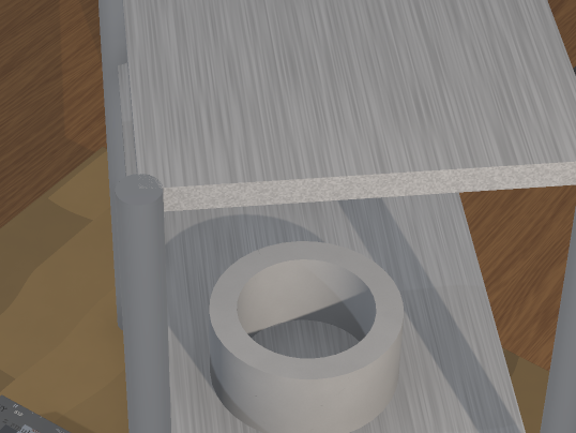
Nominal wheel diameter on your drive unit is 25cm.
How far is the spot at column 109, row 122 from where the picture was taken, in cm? Approx. 129.8 cm.
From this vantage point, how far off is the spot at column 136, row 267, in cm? Approx. 82.2 cm.
